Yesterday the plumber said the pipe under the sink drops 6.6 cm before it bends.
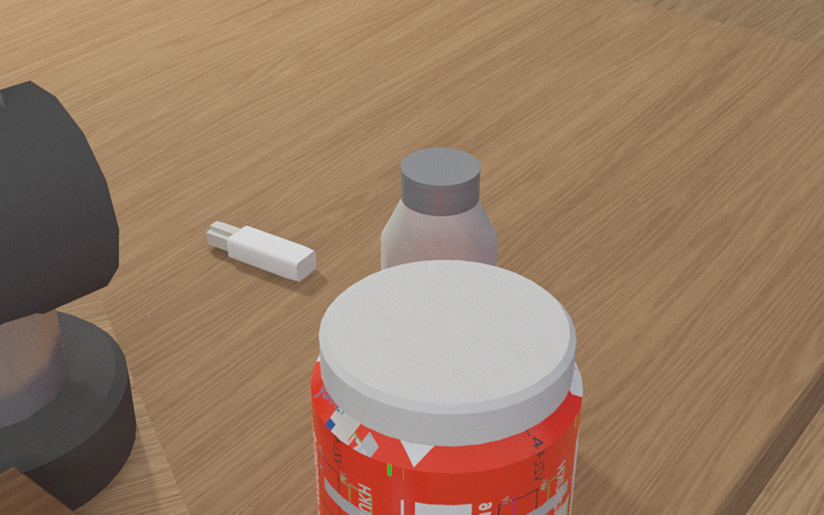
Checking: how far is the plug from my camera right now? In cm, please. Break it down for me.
Actual size ~ 1.7 cm
Edges: (255, 266), (267, 233)
Apparent size = sqrt((267 - 255)**2 + (266 - 233)**2) = 35 px
Focal length ~ 1220 px
Distance from the camera = focal length * actual size / apparent size = 1220 * 1.7 / 35 = 59.3 cm
